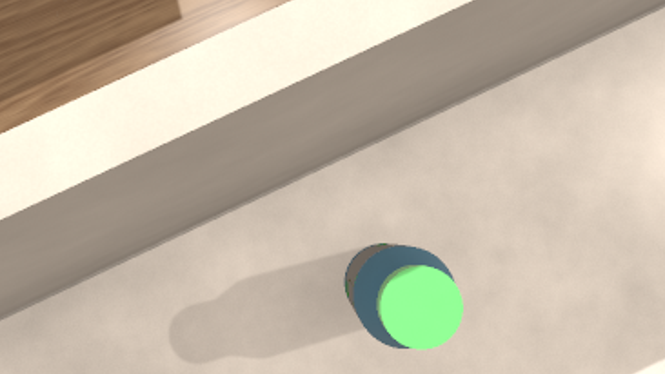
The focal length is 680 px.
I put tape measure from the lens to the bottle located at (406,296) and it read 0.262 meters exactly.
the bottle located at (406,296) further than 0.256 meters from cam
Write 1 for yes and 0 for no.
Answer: 1
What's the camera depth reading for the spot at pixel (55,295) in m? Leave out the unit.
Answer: 0.396
